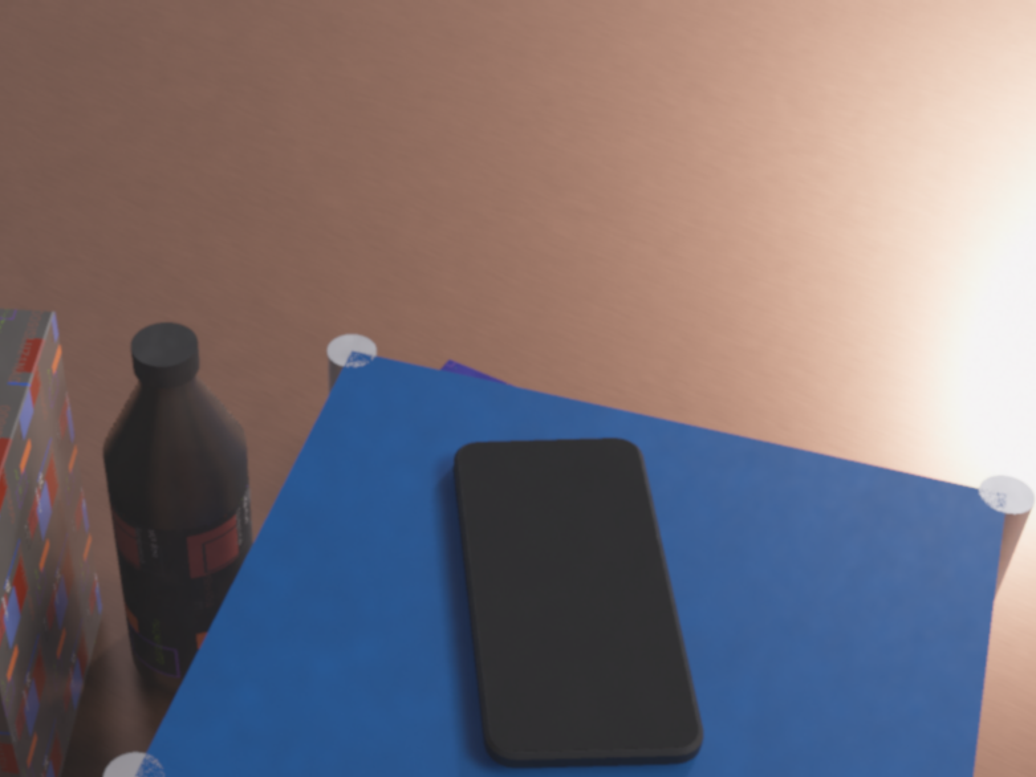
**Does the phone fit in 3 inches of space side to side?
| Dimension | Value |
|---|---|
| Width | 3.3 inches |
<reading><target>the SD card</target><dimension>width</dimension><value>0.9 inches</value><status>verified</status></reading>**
No

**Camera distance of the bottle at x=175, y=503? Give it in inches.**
Depth: 36.5 inches.

